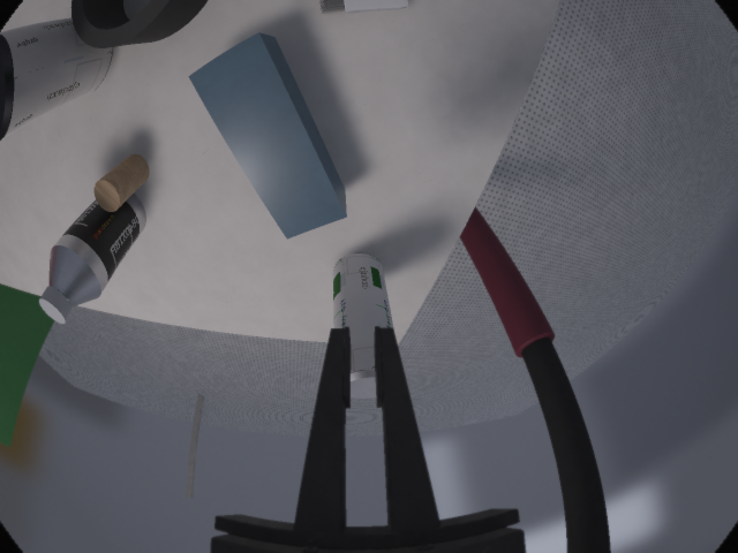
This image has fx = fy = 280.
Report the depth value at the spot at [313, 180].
173 millimeters
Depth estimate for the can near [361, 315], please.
220 millimeters
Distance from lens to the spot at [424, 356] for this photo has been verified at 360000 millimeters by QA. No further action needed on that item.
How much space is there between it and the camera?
It looks closer to 2055 millimeters, so I'd double-check that 360000 millimeters.
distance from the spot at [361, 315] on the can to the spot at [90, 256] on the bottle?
233 millimeters
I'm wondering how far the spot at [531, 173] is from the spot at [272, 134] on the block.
1208 millimeters
